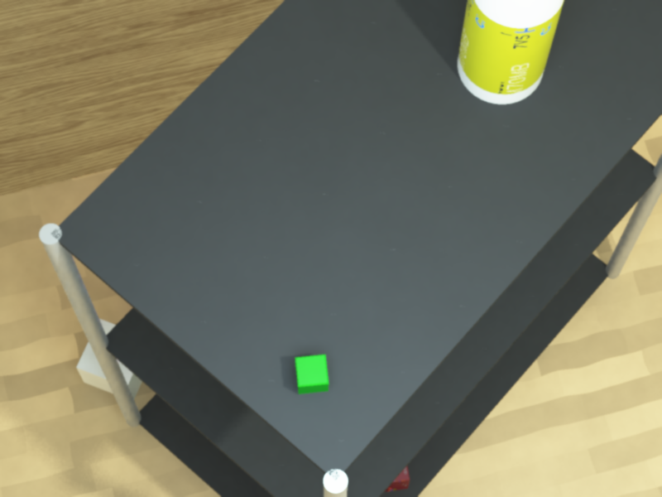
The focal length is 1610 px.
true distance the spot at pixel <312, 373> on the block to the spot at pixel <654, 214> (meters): 0.71
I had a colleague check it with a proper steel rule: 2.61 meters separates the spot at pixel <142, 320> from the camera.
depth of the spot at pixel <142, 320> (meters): 2.61
